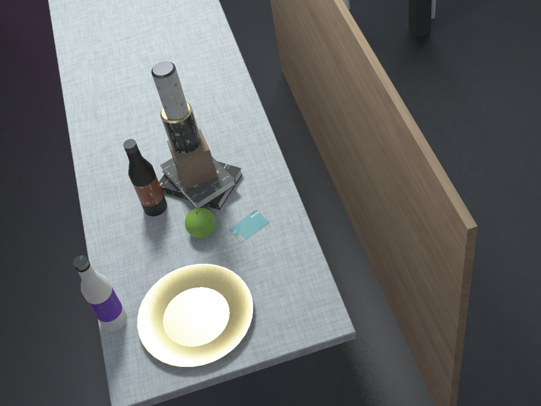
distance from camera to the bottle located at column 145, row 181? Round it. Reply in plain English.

That's 1.8 meters.

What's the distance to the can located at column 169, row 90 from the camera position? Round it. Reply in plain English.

Depth: 1.6 meters.

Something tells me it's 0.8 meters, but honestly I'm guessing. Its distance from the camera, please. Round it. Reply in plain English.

Approximately 1.6 meters.

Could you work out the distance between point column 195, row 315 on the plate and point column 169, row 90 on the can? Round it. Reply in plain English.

Around 0.5 meters.

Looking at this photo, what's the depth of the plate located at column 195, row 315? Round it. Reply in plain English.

Around 1.7 meters.

